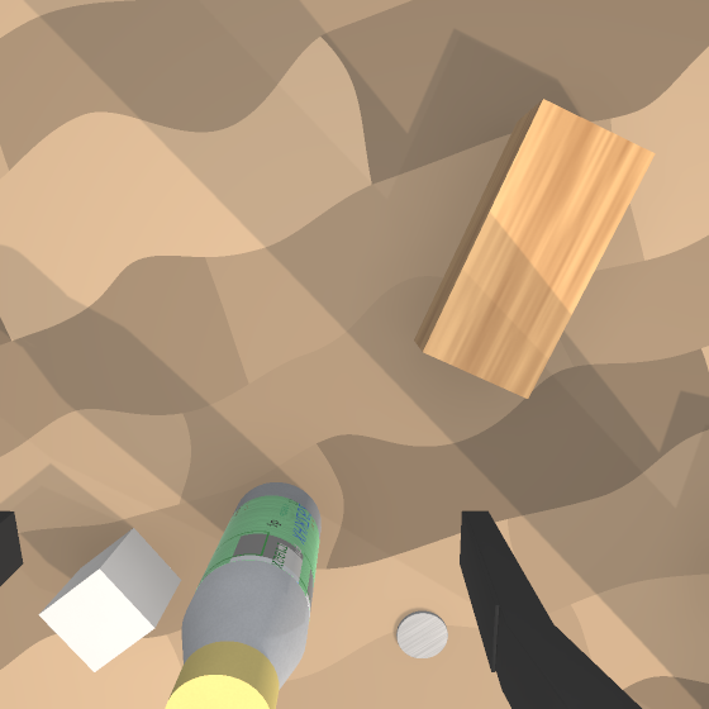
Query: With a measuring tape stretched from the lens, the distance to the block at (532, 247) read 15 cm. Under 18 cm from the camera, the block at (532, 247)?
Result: yes
